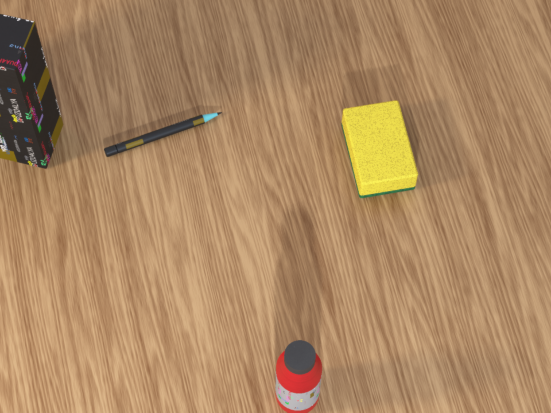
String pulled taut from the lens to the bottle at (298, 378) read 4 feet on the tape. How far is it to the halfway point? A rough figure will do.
2 feet
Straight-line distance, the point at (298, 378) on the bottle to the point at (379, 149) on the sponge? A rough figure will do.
1 foot
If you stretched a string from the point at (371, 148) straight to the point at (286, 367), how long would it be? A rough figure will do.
1 foot
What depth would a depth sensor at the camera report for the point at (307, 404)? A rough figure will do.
4 feet
